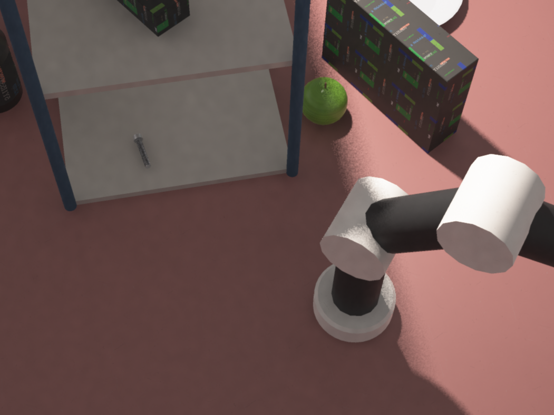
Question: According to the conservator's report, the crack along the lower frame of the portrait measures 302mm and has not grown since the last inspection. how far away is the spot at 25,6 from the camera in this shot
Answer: 1456mm

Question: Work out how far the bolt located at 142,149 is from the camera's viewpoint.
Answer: 1312mm

